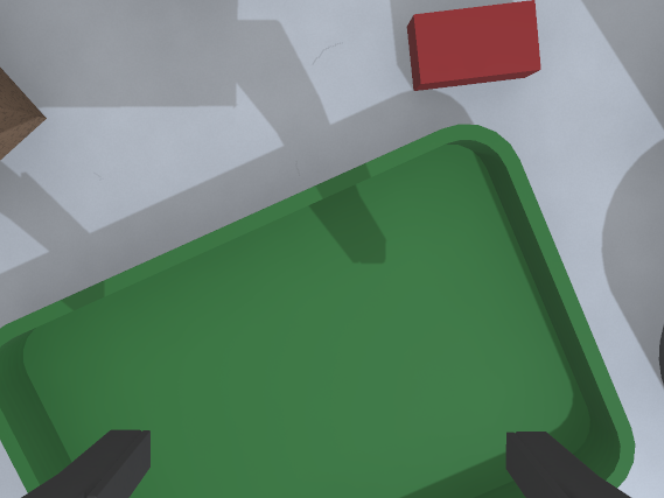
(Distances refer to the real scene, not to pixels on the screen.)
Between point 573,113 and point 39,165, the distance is 222 mm.
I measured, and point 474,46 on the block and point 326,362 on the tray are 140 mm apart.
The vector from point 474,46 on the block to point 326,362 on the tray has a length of 140 mm.
